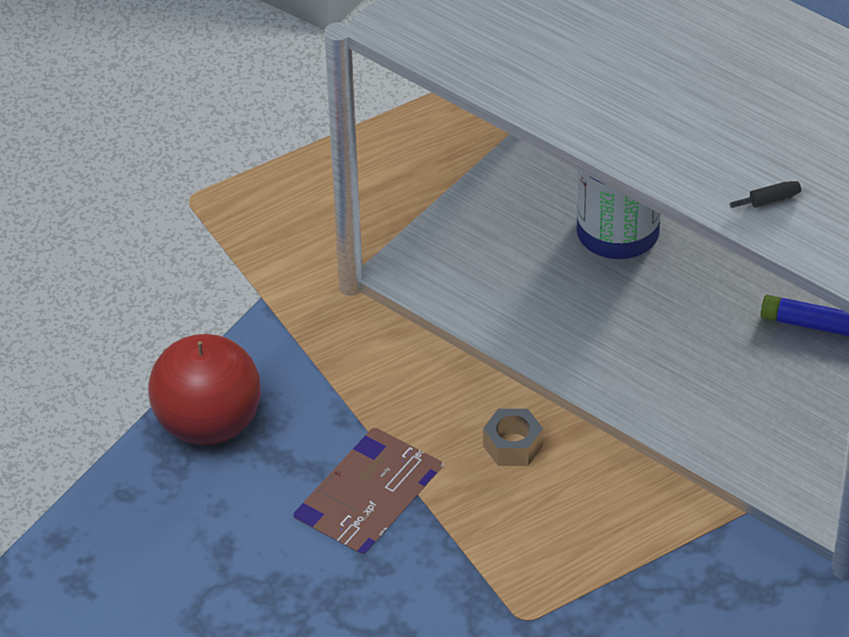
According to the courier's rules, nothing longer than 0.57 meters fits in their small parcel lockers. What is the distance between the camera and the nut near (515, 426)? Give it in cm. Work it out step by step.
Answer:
Real size ≈ 3.6 cm
Edges: (483, 437), (543, 437)
Size in the image = 543 - 483 = 60 px
Focal length ≈ 3070 px
Distance from the camera = focal length · real size / size in the image = 3070 · 3.6 / 60 = 184.2 cm
